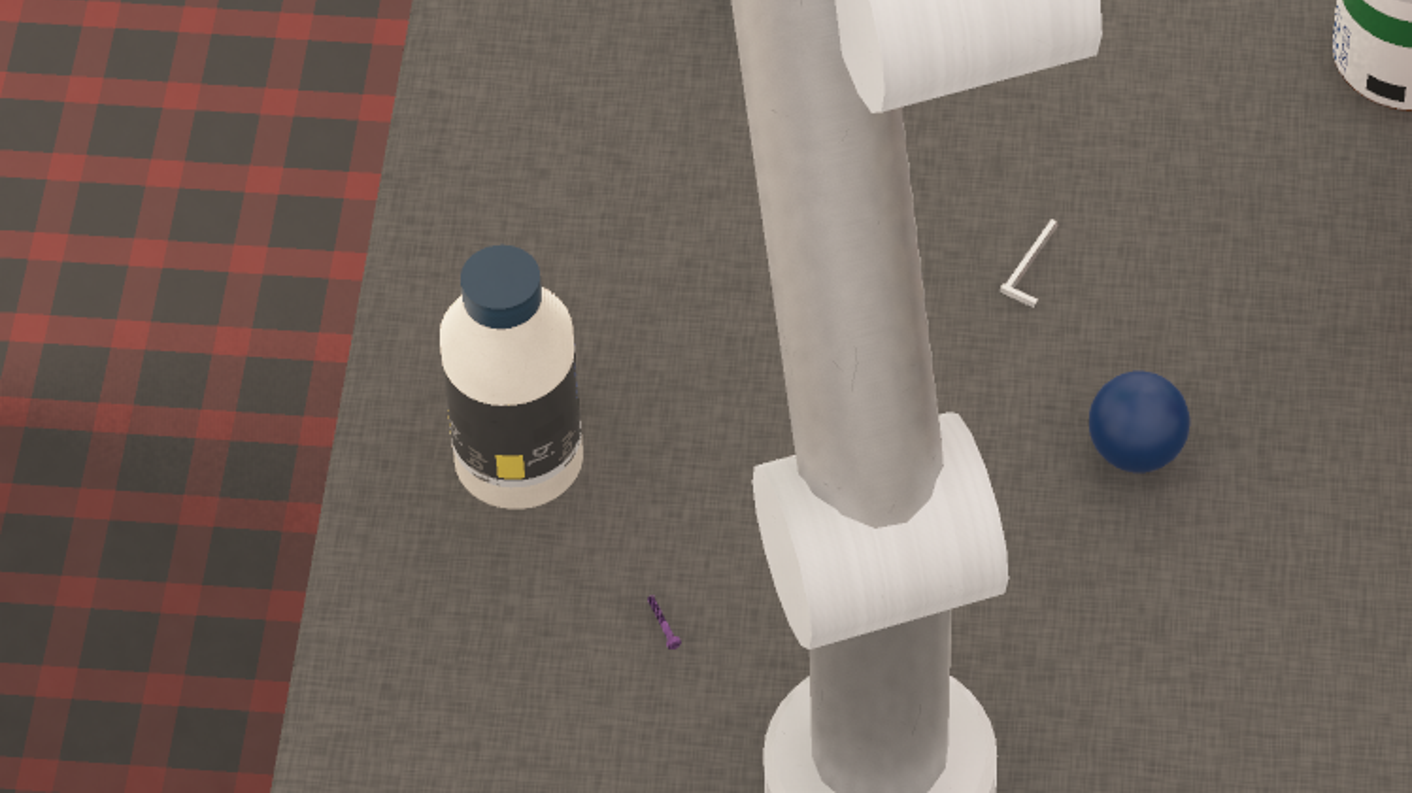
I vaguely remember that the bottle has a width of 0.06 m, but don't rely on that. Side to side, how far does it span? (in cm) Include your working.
Distance from the camera ≈ 189.6 cm
Opposite edges: (443, 383), (577, 370)
Apparent span = √((577 - 443)² + (383 - 370)²) = 135 px
Focal length ≈ 4970 px
Real span = distance from the camera · apparent span / focal length = 189.6 · 135 / 4970 = 5.2 cm
